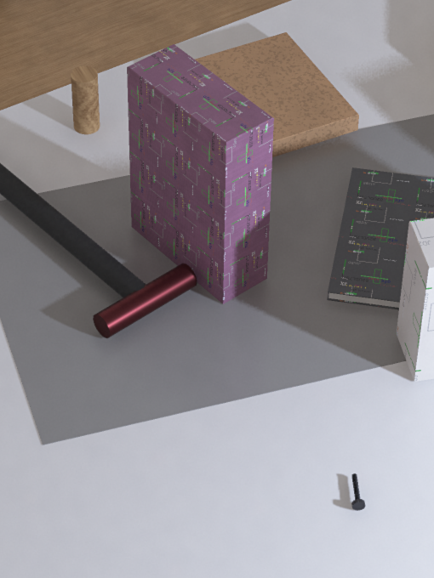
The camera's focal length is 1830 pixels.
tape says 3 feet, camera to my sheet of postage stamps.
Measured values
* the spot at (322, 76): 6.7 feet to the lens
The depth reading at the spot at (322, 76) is 6.7 feet.
